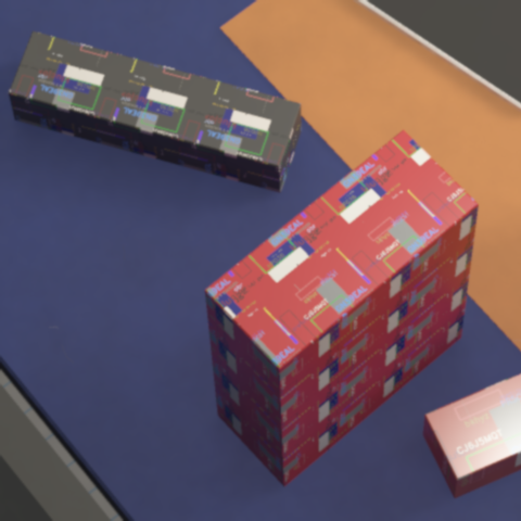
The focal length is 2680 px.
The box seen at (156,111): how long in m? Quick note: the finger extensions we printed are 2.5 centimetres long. around 0.19 m
